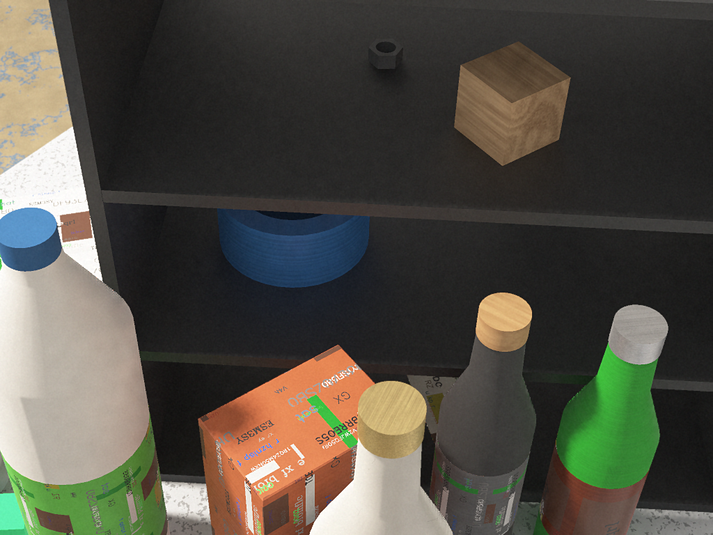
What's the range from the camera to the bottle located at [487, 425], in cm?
66.2 centimeters

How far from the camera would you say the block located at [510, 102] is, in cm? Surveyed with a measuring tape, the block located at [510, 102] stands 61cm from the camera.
61 centimeters

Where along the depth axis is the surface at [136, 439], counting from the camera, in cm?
63.8 centimeters

